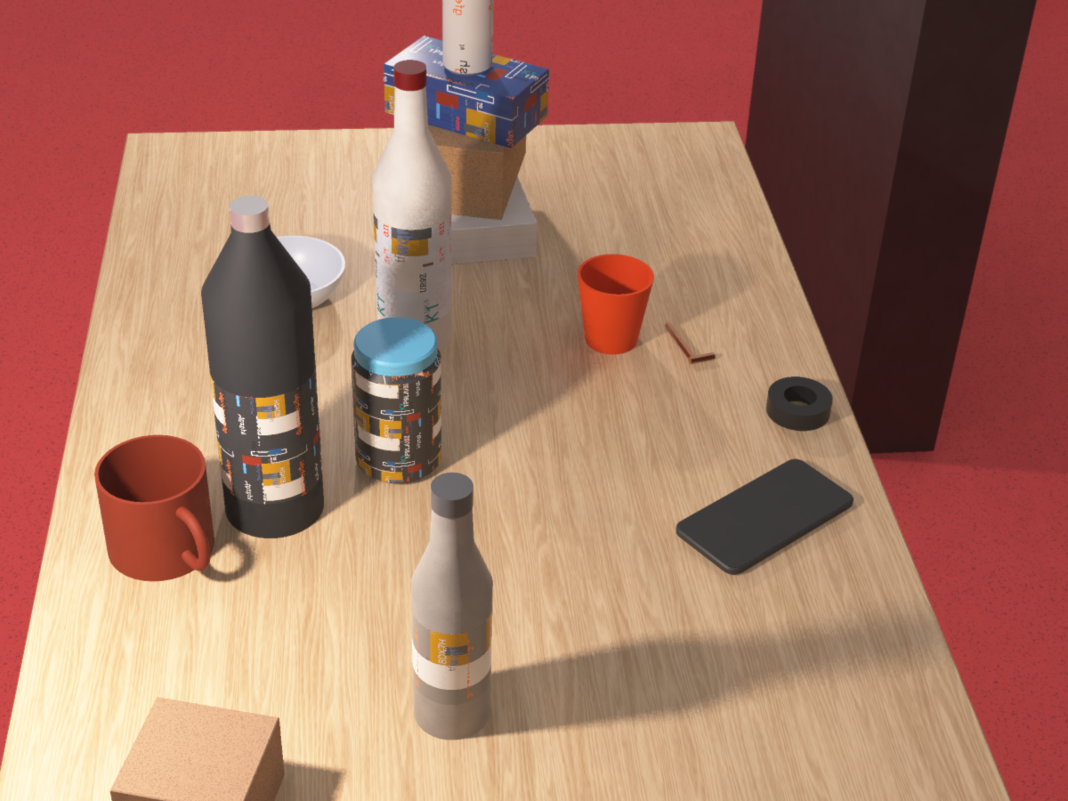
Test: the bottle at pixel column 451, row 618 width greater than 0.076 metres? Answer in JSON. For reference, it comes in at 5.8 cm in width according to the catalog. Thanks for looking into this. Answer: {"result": false}
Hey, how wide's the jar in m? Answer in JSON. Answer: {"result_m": 0.078}
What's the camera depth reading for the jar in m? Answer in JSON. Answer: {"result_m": 1.44}
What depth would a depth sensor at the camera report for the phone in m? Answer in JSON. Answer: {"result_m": 1.472}
